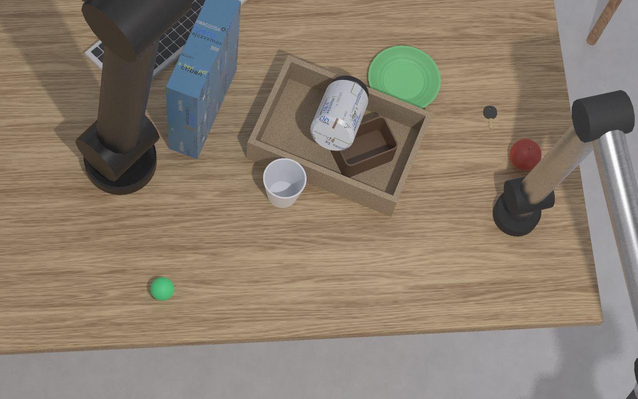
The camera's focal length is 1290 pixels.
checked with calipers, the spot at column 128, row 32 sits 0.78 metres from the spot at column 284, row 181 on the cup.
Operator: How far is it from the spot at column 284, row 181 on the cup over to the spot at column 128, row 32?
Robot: 0.78 metres
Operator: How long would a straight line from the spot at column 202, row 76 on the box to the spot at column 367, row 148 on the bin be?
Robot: 0.41 metres
